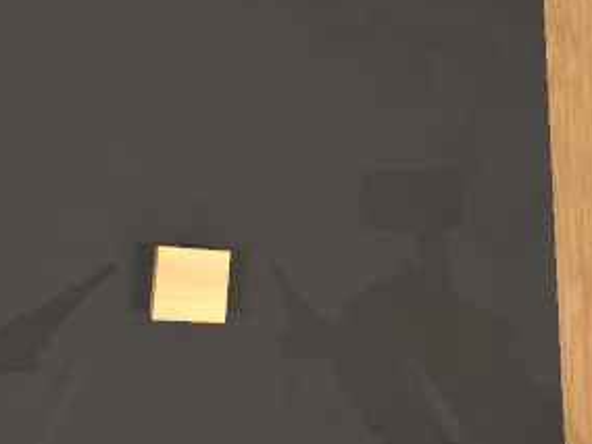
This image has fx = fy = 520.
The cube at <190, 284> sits 29.4 centimetres from the camera.
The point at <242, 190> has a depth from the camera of 35 centimetres.
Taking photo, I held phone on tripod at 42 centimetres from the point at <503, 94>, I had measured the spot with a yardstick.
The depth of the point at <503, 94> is 42 centimetres.
